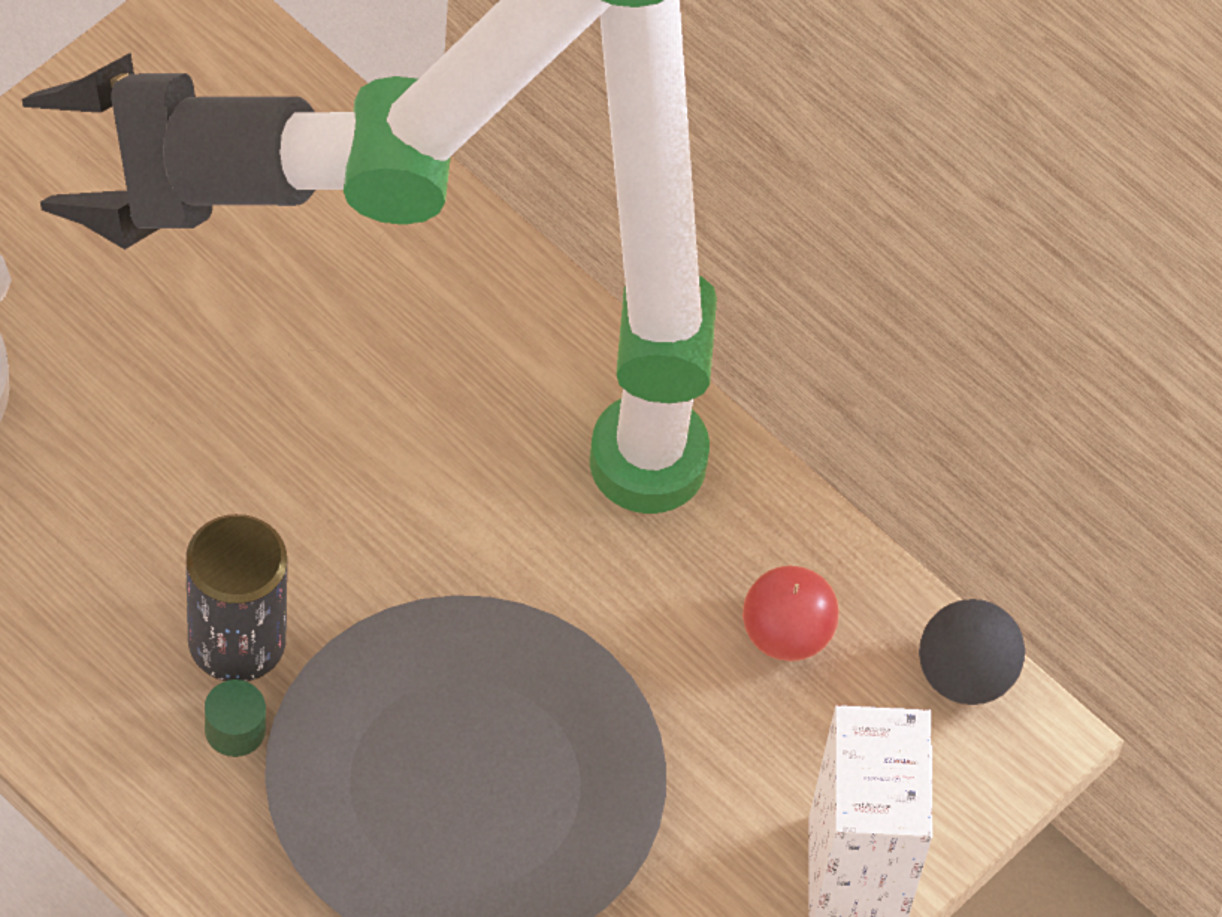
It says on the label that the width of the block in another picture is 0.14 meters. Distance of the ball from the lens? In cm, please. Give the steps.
Actual size ≈ 7.0 cm
Edge pixels: (919, 651), (1024, 651)
Size in the image = 1024 − 919 = 105 px
Focal length ≈ 4780 px
Distance from the camera = focal length × actual size ÷ size in the image = 4780 × 7.0 ÷ 105 = 318.7 cm
